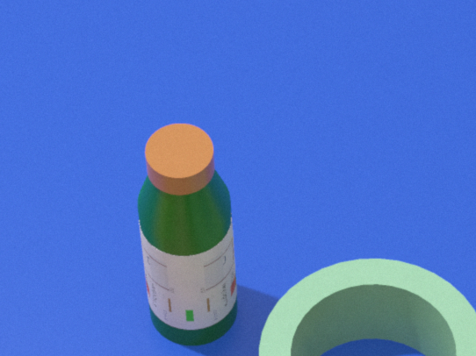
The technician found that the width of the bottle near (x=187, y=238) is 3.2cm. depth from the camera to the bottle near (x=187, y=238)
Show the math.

True span ≈ 3.2 cm (given)
Edge pixels: (141, 238), (231, 231)
Apparent span = √((231 − 141)² + (238 − 231)²) = 90 px
Focal length ≈ 2580 px
Depth = focal length × true span / apparent span = 2580 × 3.2 / 90 = 91.7 cm
